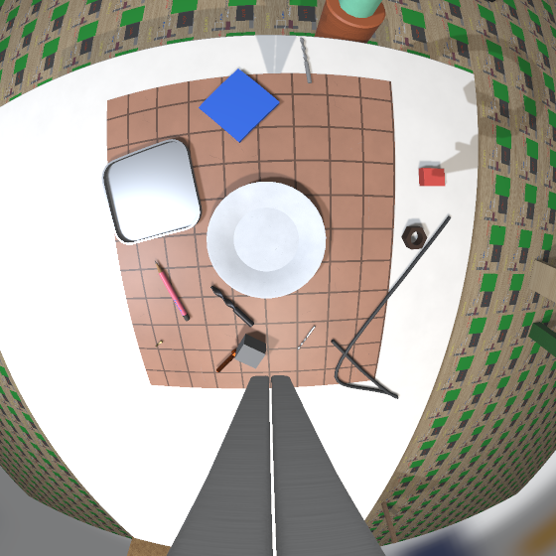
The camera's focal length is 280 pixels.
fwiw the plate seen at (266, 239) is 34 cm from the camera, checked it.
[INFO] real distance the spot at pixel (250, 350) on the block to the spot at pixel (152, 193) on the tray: 24 cm.
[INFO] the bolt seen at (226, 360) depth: 39 cm.
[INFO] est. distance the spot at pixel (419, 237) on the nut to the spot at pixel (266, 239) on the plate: 21 cm.
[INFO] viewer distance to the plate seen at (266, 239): 34 cm.
